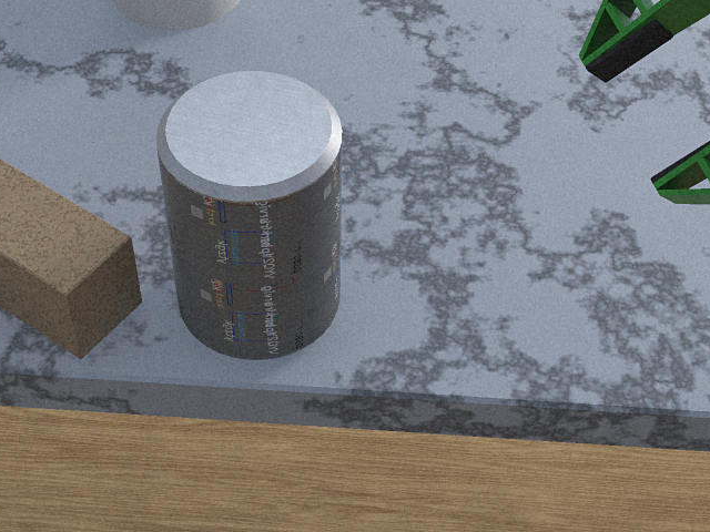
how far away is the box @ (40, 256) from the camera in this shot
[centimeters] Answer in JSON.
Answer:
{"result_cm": 56.6}
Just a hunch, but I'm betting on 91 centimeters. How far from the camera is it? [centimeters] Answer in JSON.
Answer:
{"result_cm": 56.6}
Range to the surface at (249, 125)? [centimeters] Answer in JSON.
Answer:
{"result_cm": 52.8}
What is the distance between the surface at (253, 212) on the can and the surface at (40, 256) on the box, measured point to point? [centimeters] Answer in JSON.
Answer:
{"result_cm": 11.1}
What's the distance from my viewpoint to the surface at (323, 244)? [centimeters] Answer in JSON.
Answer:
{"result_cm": 54.9}
